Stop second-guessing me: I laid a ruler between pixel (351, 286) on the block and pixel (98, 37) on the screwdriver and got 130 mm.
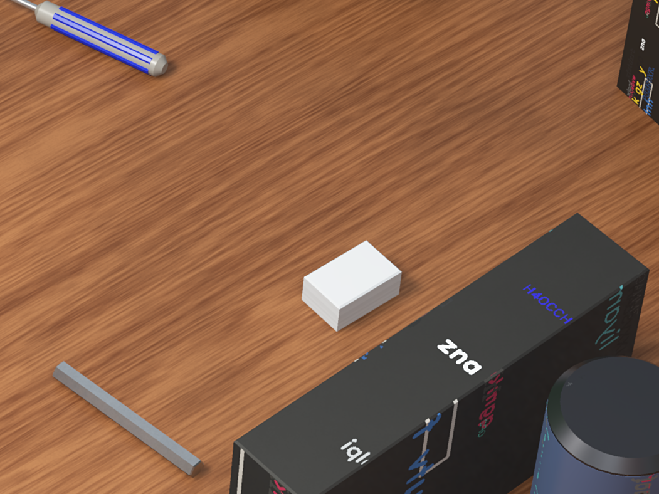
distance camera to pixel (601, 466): 868 mm.
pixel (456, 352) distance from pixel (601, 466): 80 mm.
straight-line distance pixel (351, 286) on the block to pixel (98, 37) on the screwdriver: 130 mm.
